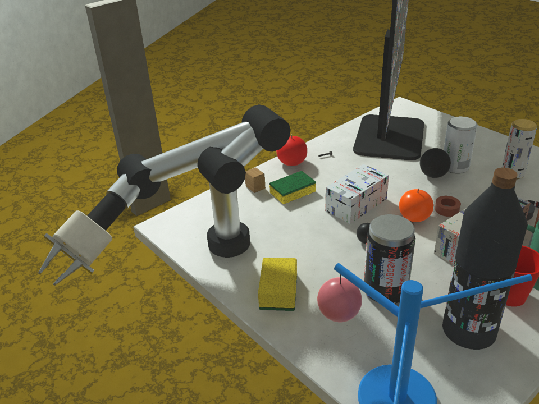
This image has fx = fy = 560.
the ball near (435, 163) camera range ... 51 in.
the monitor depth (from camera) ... 60 in.
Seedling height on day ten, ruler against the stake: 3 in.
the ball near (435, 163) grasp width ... 3 in.
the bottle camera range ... 32 in.
